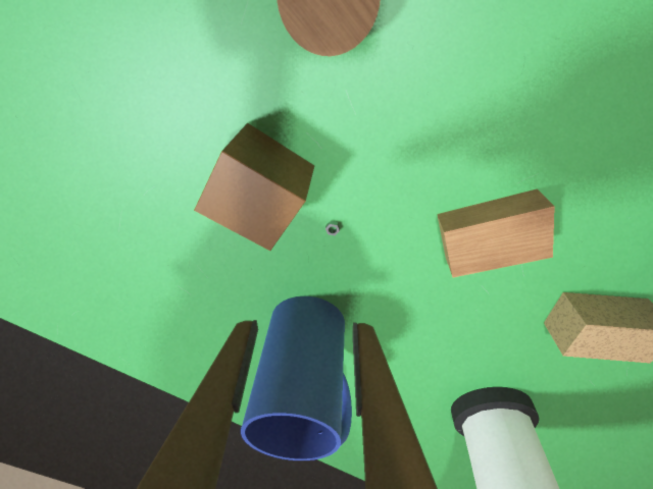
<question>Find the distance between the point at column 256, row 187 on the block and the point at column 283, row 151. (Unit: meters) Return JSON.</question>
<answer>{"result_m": 0.04}</answer>
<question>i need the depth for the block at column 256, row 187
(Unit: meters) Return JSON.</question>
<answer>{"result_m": 0.18}</answer>
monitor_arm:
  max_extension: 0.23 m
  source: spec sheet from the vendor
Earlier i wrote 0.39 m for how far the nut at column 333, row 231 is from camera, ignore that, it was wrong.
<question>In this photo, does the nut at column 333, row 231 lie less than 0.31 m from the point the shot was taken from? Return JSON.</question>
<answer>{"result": true}</answer>
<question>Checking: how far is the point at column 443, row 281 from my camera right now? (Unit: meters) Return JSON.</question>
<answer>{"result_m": 0.28}</answer>
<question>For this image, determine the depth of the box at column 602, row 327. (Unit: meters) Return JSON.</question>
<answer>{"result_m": 0.25}</answer>
